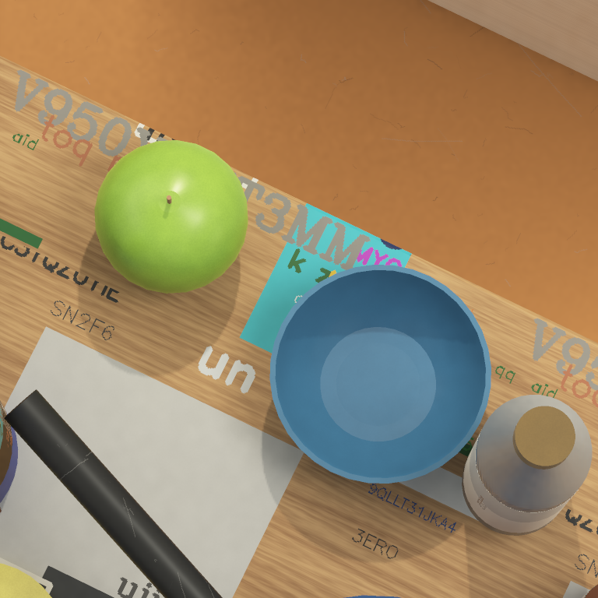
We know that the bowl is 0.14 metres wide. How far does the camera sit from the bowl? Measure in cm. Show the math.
True span = 14.0 cm (as stated)
Edge pixels: (270, 374), (490, 374)
Span in the image = 490 - 270 = 220 px
Focal length: about 3100 px
Distance from the camera = focal length * true span / span in the image = 3100 * 14.0 / 220 = 197.3 cm
